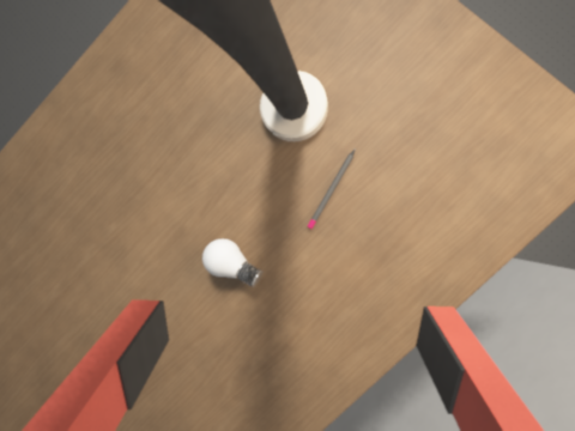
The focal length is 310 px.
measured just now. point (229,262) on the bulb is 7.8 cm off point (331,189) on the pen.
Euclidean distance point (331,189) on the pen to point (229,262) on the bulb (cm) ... 7.8
